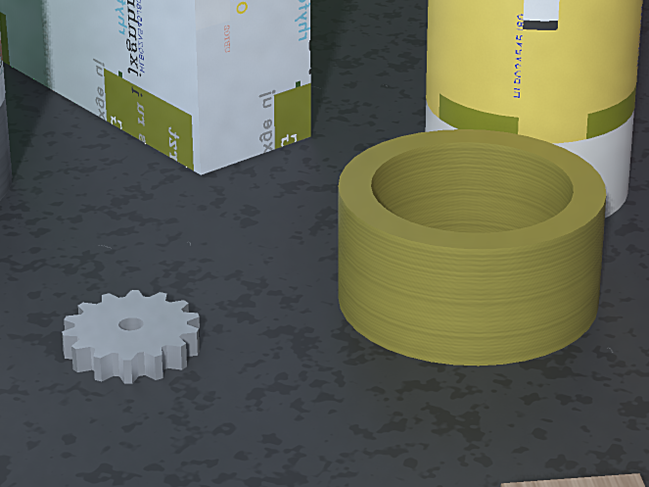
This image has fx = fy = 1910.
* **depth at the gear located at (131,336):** 695mm.
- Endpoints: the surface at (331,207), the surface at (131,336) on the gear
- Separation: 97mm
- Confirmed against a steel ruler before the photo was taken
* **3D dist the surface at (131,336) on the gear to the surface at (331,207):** 97mm.
